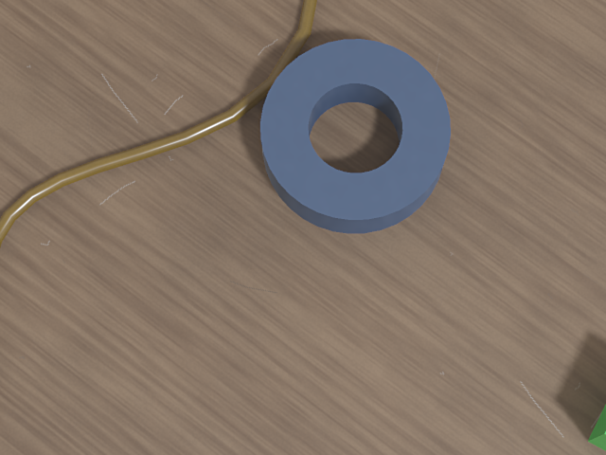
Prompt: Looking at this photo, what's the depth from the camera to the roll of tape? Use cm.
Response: About 44.8 cm.

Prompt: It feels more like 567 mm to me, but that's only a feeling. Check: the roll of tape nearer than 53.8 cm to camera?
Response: Yep.

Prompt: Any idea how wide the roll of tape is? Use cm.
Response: The roll of tape: about 6.4 cm.

